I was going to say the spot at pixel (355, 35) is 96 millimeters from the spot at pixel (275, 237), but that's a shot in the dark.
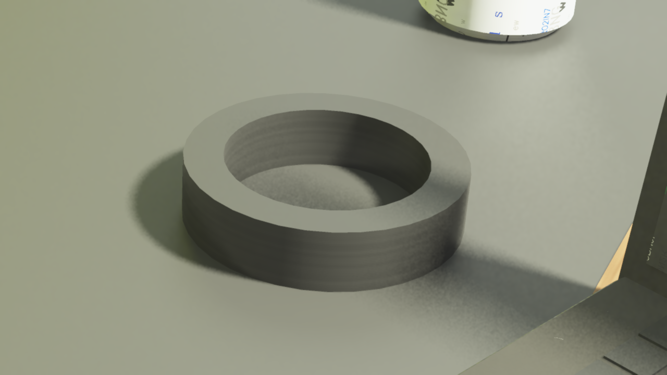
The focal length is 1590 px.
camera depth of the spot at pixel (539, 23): 734 millimeters
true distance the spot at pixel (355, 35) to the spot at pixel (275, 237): 216 millimeters
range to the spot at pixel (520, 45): 738 millimeters
